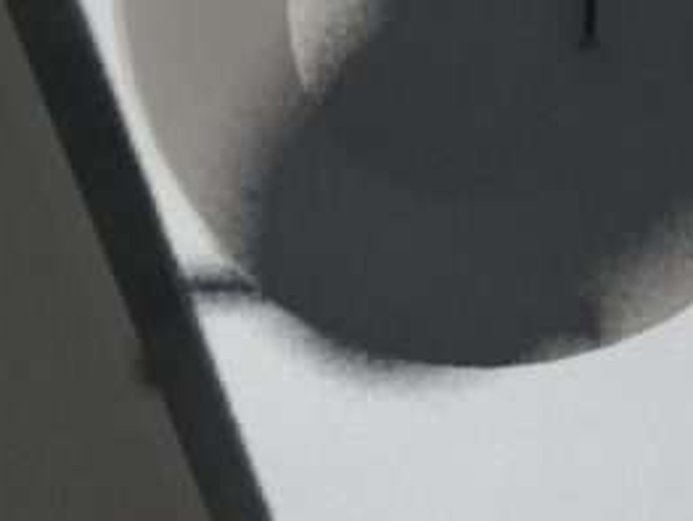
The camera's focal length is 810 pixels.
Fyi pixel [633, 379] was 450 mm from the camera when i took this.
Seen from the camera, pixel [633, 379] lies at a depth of 450 mm.
